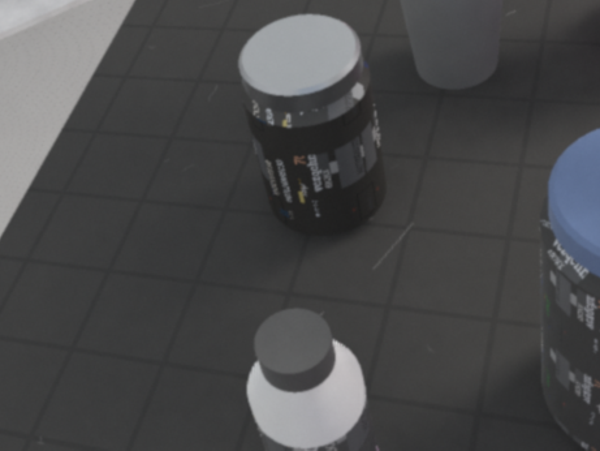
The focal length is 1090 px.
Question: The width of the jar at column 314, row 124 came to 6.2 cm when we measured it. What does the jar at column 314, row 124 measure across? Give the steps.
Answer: Physical size = 6.2 cm (as stated)
No estimate is needed, so the answer is 6.2 cm.
